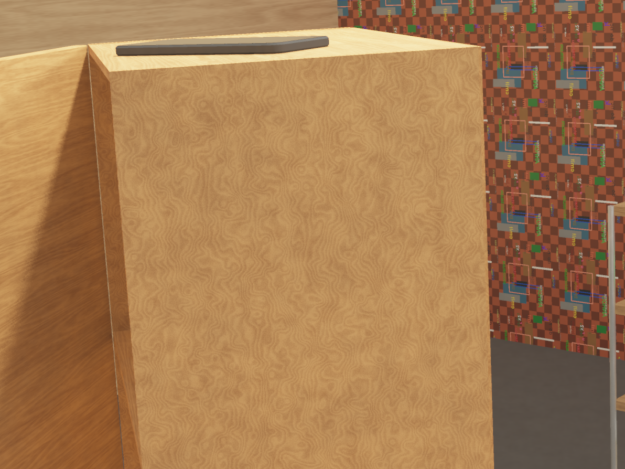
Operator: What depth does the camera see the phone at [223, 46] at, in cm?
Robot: Approximately 100.2cm.
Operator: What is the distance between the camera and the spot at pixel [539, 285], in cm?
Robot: About 456cm.
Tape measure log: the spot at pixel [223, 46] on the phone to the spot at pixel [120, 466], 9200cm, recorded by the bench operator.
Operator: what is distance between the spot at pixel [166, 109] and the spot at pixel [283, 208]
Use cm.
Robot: About 10.5cm.
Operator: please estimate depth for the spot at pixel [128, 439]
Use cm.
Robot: About 134.5cm.
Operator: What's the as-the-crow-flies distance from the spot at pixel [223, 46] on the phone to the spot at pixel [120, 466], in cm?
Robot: Roughly 52.1cm. The 9200cm figure must have the wrong number or unit.
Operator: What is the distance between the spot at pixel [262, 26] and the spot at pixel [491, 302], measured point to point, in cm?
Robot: Roughly 124.4cm in a straight line.
